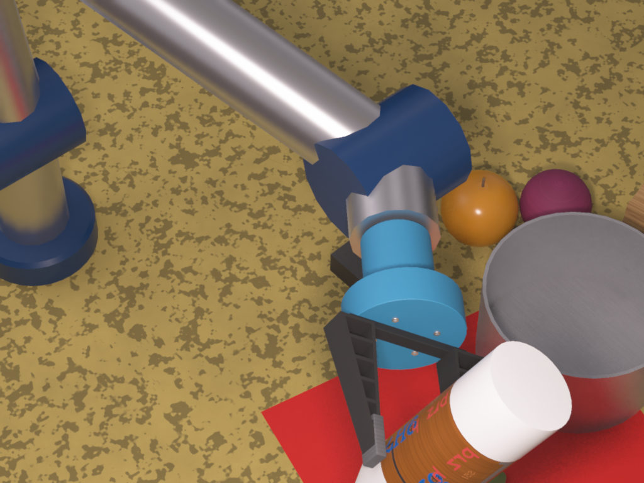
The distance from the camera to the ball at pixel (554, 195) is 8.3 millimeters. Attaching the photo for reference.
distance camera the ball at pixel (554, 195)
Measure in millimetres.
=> It looks closer to 1426 millimeters, so I'd double-check that 8.3 millimeters.
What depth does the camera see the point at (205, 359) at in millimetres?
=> 1393 millimeters.
